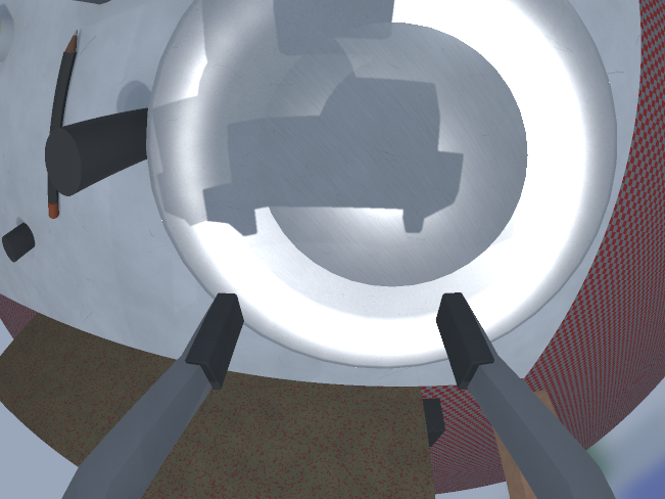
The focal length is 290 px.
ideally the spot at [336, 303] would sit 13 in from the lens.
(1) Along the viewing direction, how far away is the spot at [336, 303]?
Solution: ~6.3 in.
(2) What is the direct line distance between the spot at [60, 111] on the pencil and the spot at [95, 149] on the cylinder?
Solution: ~4.3 in.
